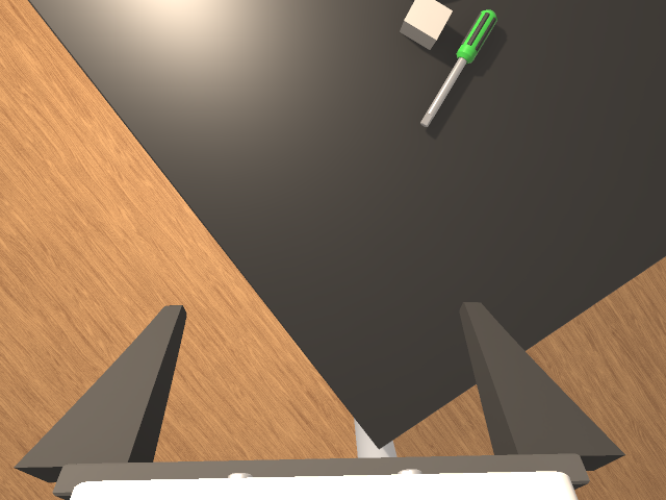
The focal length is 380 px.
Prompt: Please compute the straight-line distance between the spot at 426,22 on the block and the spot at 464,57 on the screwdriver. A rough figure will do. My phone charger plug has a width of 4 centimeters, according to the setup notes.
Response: 5 centimeters

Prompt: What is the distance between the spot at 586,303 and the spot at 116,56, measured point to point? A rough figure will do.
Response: 50 centimeters

